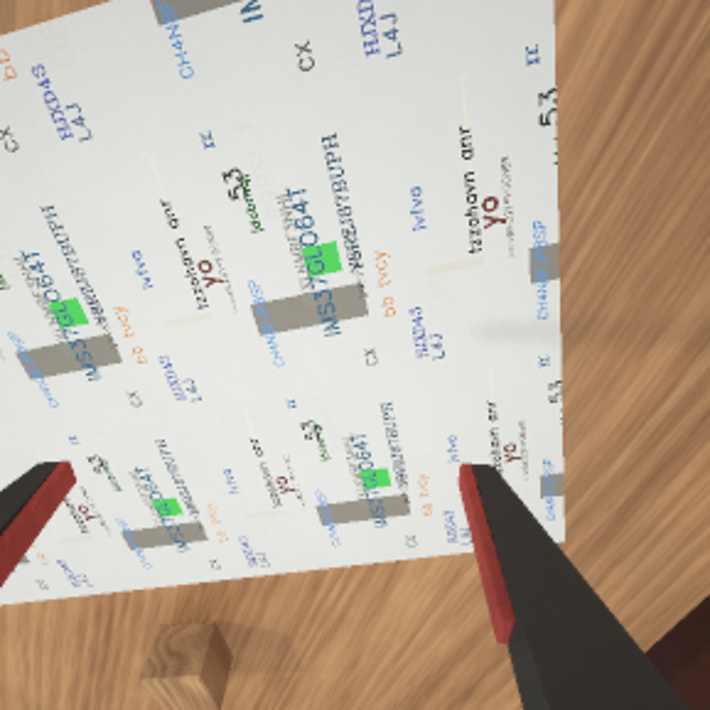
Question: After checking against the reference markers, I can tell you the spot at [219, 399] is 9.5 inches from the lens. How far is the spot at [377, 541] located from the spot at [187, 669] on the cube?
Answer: Roughly 5.3 inches.

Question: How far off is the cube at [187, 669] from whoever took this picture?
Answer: Roughly 11.2 inches.

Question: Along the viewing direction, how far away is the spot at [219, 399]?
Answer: 9.5 inches.

